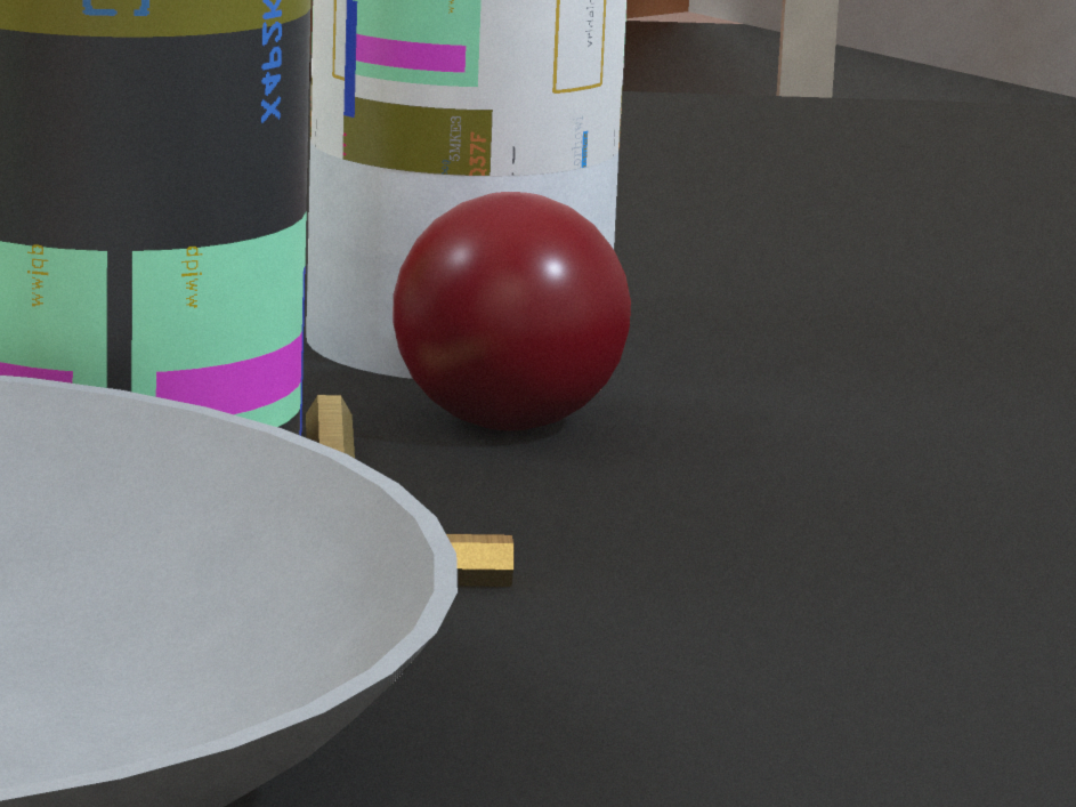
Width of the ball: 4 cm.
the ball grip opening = 4 cm
